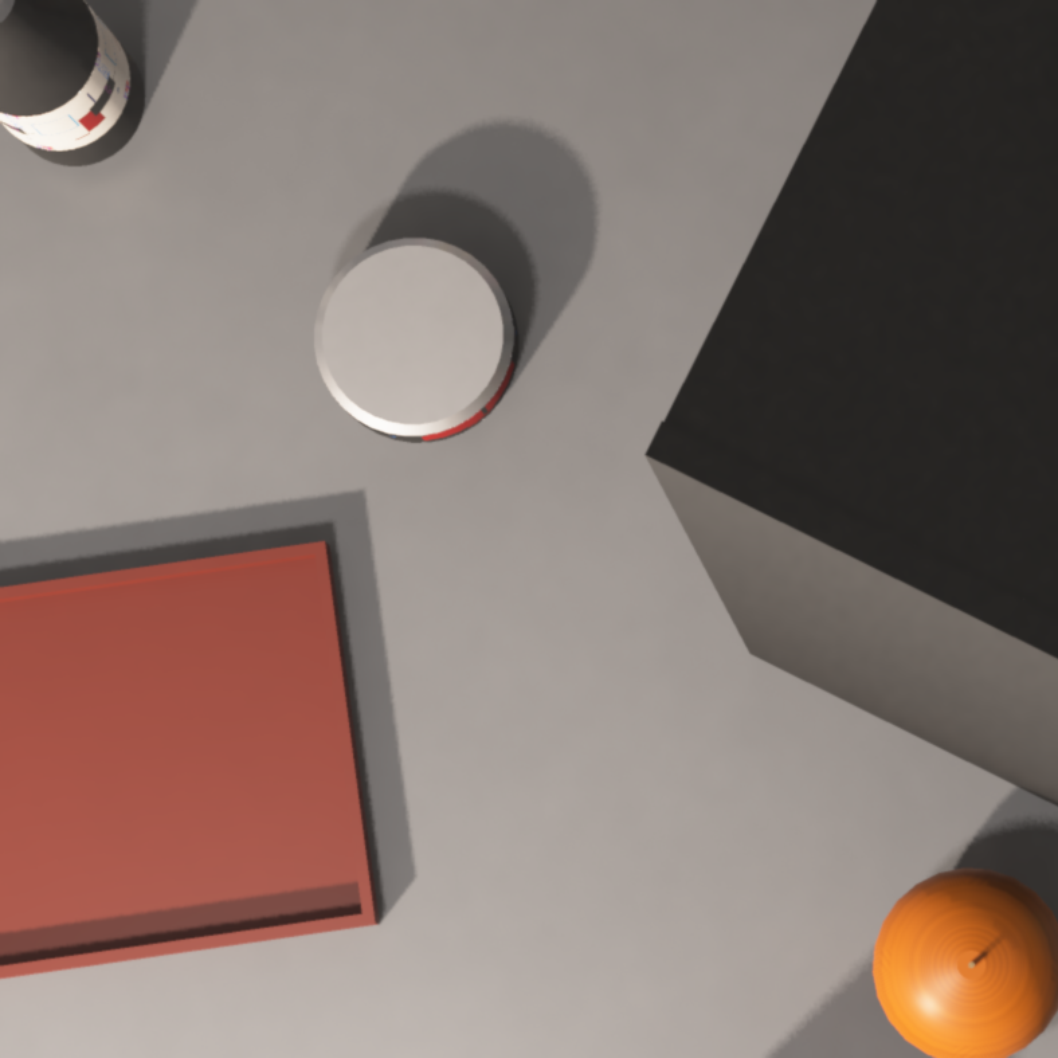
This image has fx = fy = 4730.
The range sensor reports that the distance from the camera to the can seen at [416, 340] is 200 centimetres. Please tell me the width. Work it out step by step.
Depth = 200.0 cm (your figure)
Opposite edges: (330, 392), (501, 290)
Span in the image = sqrt((501 - 330)^2 + (392 - 290)^2) = 199 px
Real span = depth * span in the image / focal length = 200.0 * 199 / 4730 = 8.4 cm
